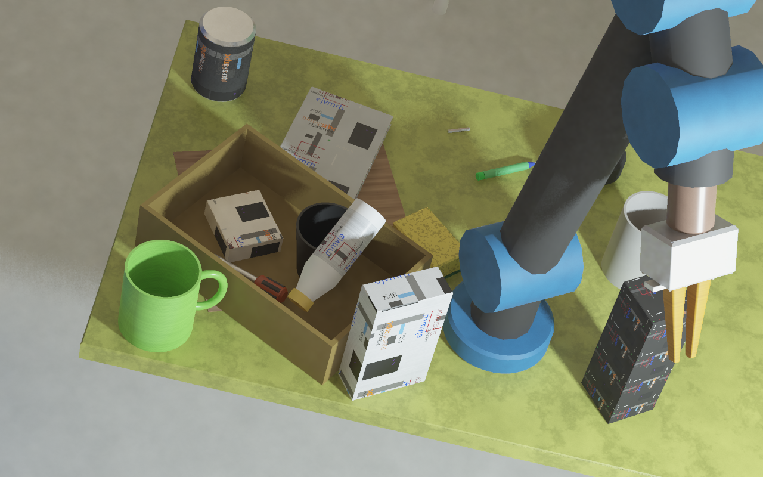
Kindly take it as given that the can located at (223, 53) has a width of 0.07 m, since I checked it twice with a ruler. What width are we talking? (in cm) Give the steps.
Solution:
True span = 7.0 cm, as given
So the width is 7.0 cm.
